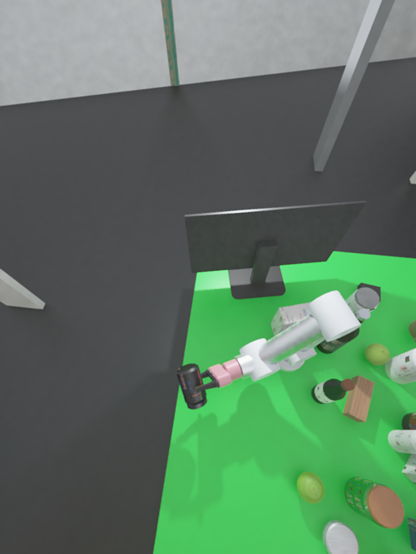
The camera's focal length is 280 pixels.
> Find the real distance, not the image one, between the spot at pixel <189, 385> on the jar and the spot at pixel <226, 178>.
74.8 inches
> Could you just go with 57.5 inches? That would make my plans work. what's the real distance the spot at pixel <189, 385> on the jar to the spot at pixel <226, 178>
74.8 inches
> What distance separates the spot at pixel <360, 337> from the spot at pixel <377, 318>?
4.4 inches
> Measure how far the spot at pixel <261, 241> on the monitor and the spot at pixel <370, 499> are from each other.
29.1 inches
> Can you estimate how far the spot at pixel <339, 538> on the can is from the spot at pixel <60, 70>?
146.6 inches
